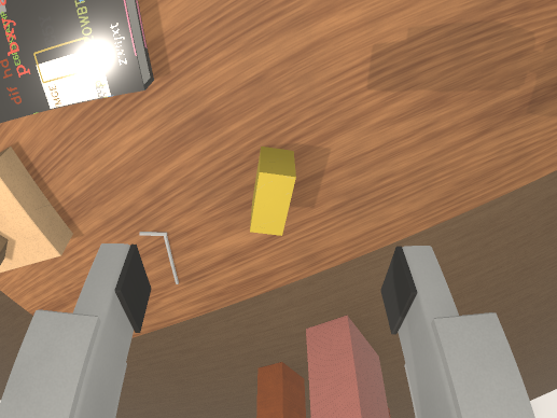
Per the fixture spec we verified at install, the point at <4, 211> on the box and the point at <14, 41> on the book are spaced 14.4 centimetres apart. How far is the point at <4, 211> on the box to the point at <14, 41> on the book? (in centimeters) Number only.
14.4

